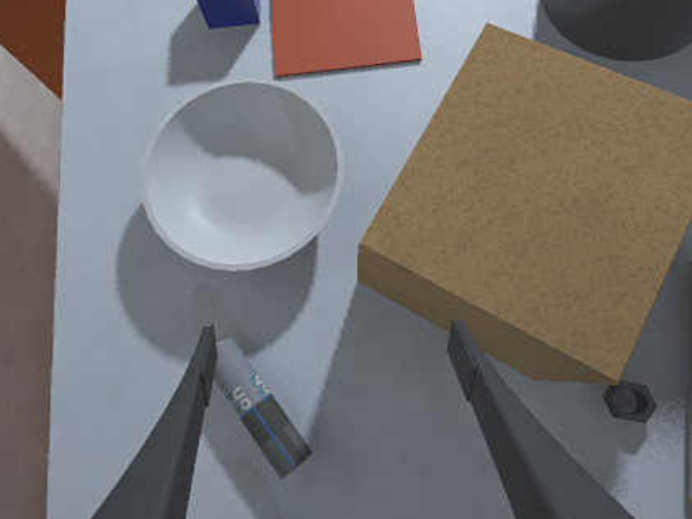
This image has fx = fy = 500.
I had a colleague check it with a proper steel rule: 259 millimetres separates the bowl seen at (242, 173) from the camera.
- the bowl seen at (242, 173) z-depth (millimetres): 259
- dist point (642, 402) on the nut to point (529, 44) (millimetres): 159
